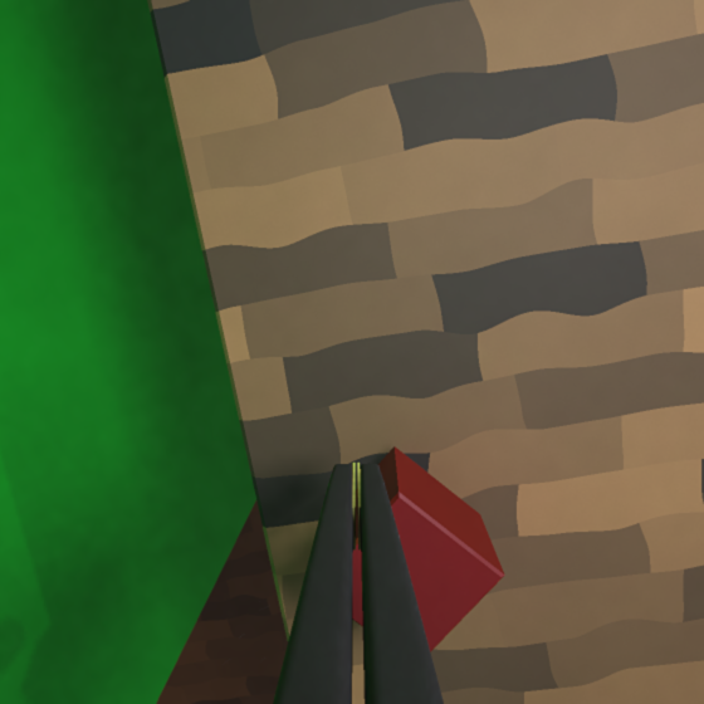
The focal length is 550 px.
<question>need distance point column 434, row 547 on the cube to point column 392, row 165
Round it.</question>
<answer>13 centimeters</answer>
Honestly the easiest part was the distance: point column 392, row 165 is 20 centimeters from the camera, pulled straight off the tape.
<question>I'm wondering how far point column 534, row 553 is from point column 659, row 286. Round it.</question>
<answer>12 centimeters</answer>
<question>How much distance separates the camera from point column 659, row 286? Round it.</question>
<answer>20 centimeters</answer>
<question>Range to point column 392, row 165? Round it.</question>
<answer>20 centimeters</answer>
